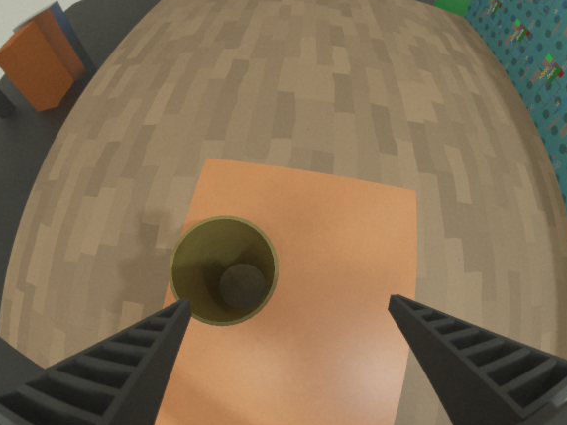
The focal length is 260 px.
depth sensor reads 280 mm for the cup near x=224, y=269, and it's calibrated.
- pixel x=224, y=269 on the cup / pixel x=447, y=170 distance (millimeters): 346
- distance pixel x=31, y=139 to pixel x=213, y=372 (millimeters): 2187
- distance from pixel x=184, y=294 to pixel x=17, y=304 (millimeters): 376
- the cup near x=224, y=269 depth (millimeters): 280
